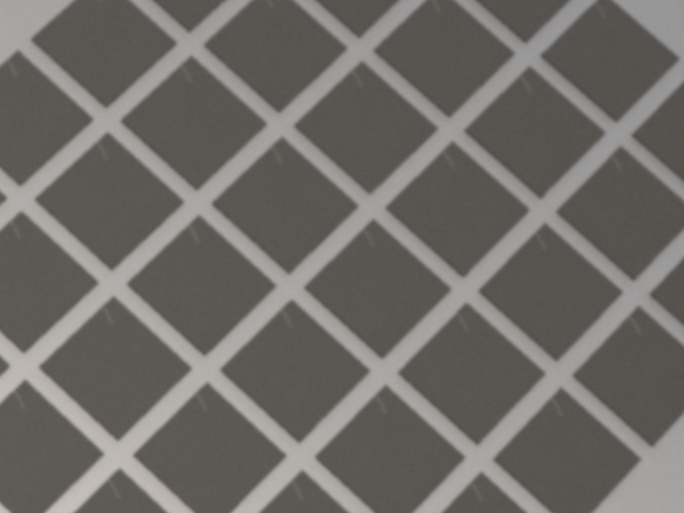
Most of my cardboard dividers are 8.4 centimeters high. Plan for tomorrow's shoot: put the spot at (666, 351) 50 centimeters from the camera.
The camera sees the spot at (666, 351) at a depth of 49 centimeters.
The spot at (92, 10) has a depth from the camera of 50 centimeters.
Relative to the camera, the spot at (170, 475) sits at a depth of 47 centimeters.
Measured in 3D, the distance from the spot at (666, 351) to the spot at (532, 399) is 2 centimeters.
